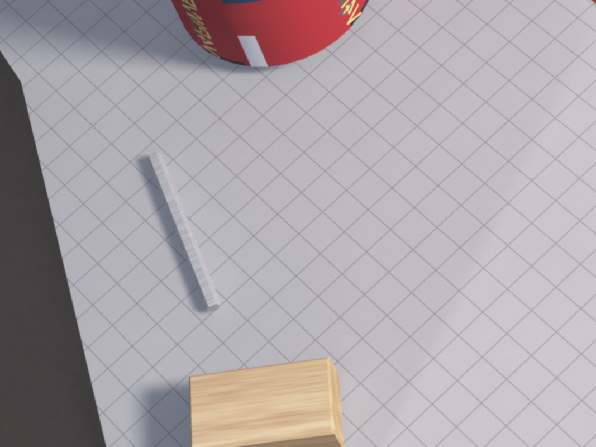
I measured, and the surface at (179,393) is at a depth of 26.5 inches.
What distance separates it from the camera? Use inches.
26.5 inches

